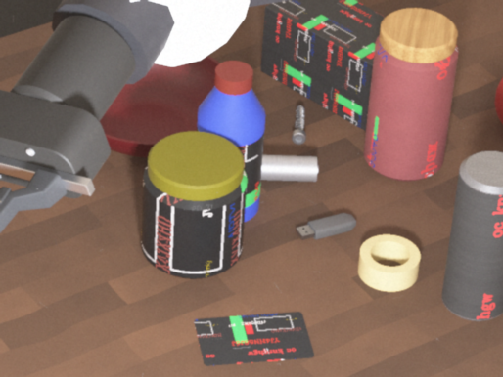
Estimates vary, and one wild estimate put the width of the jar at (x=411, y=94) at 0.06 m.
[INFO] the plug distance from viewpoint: 1.86 m.
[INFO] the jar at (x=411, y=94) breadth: 0.07 m.
